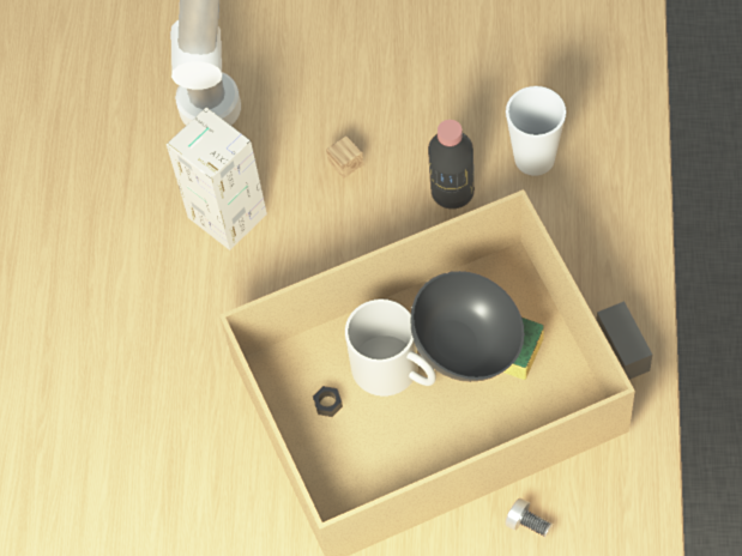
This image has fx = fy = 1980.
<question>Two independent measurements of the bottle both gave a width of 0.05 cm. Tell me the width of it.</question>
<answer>I think there's been a mix-up: it looks like 0.05 meters, not 0.05 cm.</answer>
